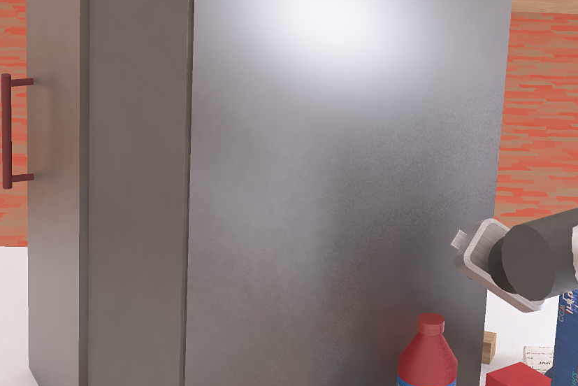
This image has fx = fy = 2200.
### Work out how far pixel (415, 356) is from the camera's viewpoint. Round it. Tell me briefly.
Pixel (415, 356) sits 2.4 meters from the camera.

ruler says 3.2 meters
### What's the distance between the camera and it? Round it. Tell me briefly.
The distance between the lens and pixel (415, 356) is 3.2 meters.

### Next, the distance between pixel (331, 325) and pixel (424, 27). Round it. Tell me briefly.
A straight line from pixel (331, 325) to pixel (424, 27) would be 0.5 meters long.

